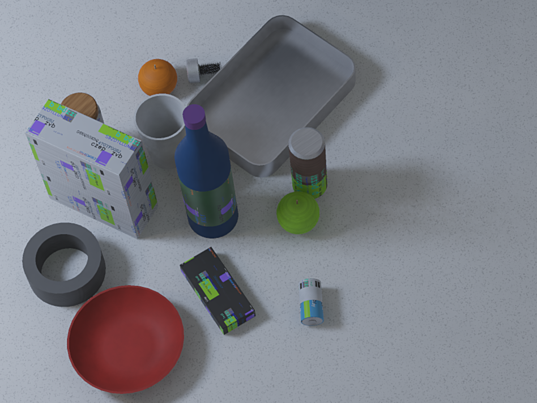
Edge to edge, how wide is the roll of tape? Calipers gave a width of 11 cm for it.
11 cm, as you mentioned.
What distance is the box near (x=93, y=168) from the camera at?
226 cm from the camera.
